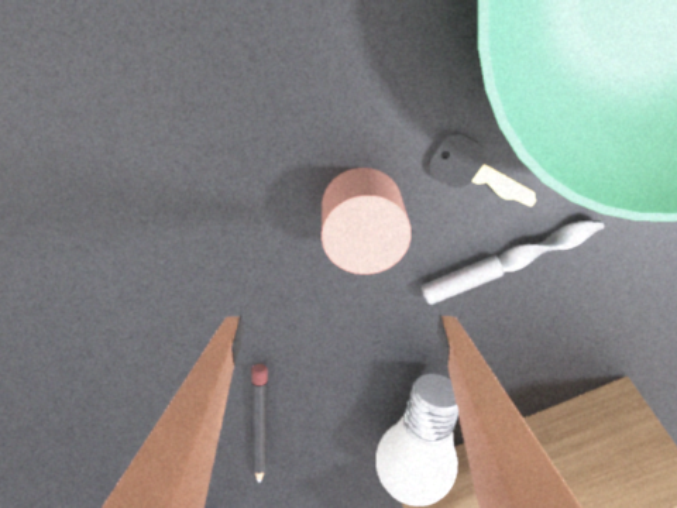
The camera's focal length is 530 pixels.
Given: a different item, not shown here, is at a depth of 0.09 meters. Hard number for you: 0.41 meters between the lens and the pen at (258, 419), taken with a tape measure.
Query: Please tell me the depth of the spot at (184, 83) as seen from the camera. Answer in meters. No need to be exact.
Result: 0.29 meters.
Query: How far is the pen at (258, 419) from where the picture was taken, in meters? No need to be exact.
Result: 0.41 meters.
